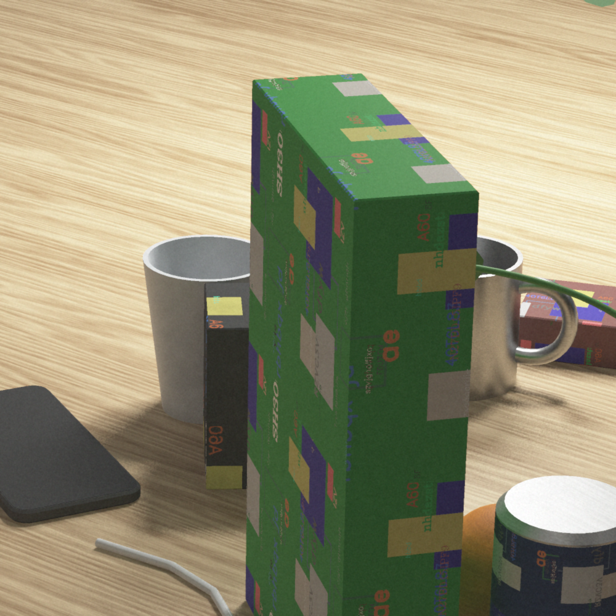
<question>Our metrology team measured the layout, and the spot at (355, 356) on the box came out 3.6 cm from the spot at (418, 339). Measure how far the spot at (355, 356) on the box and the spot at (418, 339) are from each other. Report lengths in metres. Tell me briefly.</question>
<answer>The answer is 0.036 metres.</answer>
